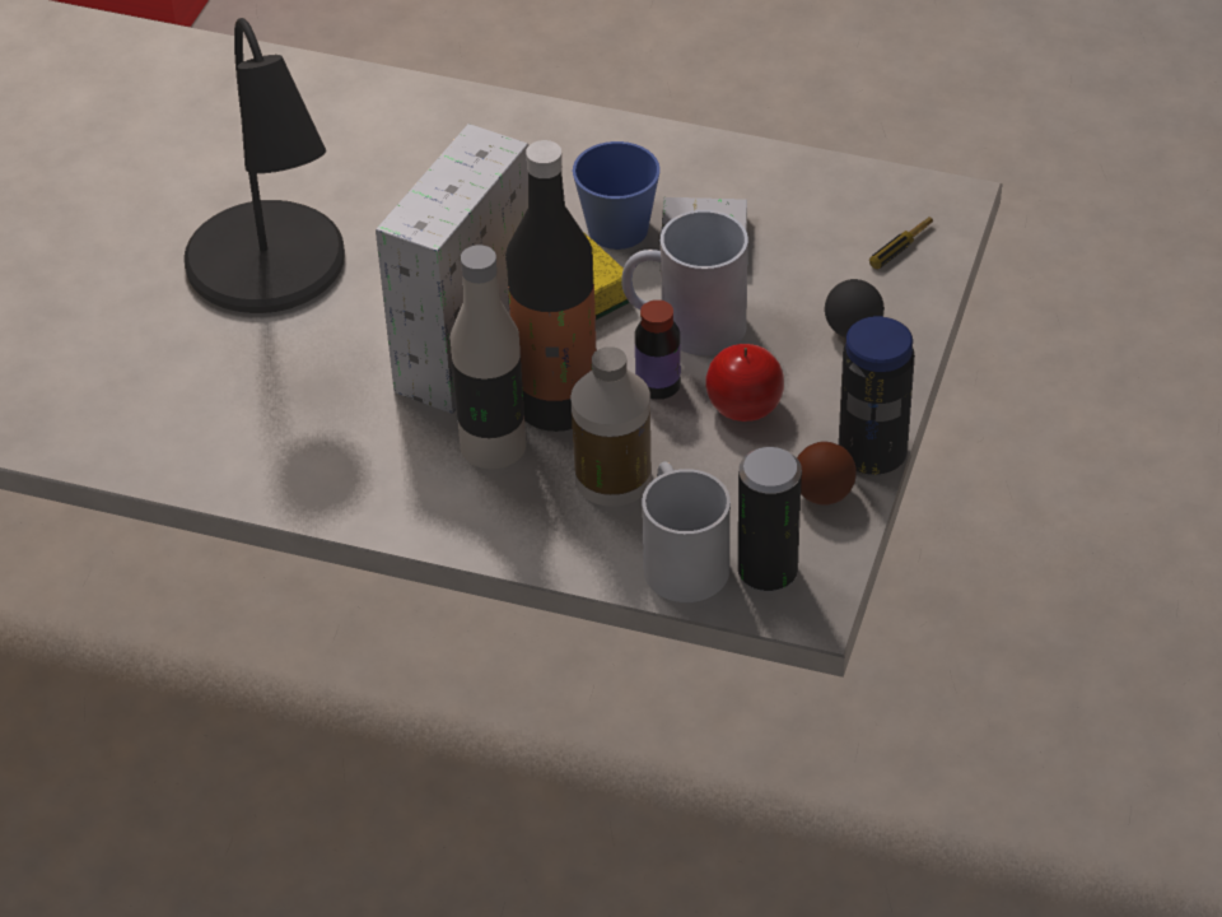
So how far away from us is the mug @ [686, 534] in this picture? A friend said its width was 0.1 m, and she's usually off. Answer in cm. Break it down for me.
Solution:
True size ≈ 7.3 cm
Opposite edges: (643, 532), (730, 532)
Size in the image = 730 - 643 = 87 px
Focal length ≈ 2780 px
Depth = focal length · true size / size in the image = 2780 · 7.3 / 87 = 233.3 cm
